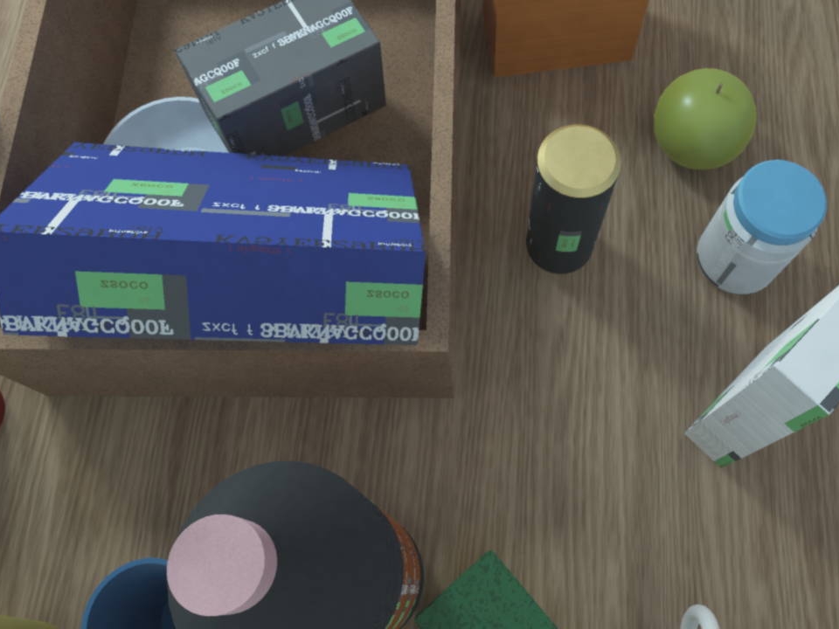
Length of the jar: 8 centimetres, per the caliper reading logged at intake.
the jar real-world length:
8 centimetres
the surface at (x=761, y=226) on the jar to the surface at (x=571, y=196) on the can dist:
10 centimetres
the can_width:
4 centimetres
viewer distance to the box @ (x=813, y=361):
30 centimetres
